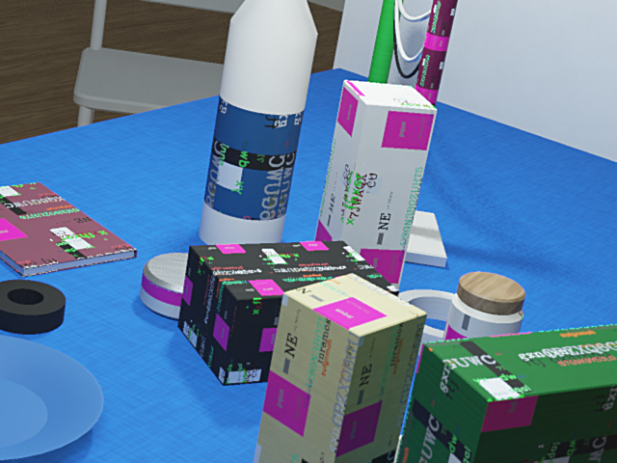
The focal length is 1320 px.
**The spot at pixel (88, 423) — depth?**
98.2 cm

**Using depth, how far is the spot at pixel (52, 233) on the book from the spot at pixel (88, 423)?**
37.6 cm

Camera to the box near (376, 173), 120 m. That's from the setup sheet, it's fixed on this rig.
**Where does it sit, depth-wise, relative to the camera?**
It looks closer to 124.5 cm, so I'd double-check that 120 m.

